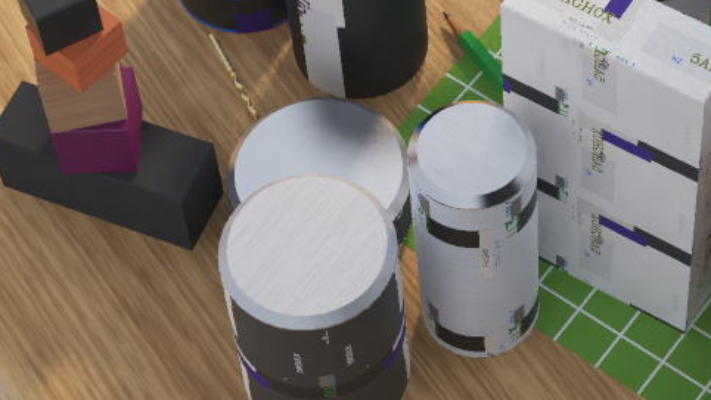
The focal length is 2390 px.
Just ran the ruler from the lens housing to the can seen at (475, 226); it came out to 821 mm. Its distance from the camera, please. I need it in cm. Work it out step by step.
Depth ≈ 82.1 cm (as stated)
No estimate is needed, so the answer is 82.1 cm.
